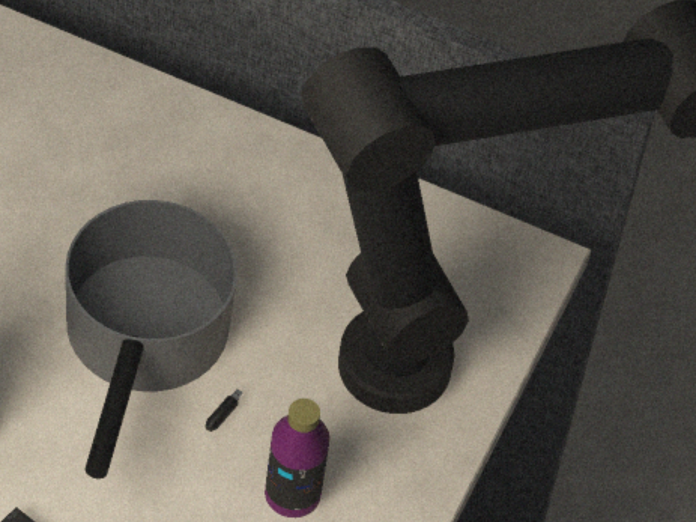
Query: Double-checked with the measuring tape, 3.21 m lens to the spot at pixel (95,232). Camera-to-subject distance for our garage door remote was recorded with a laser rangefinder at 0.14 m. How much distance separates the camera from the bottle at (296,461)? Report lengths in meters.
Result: 3.04 m
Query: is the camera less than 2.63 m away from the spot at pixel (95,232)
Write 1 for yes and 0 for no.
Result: 0
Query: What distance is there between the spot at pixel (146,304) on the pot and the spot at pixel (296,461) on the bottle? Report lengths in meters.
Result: 0.3 m
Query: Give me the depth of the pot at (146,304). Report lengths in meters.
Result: 3.25 m
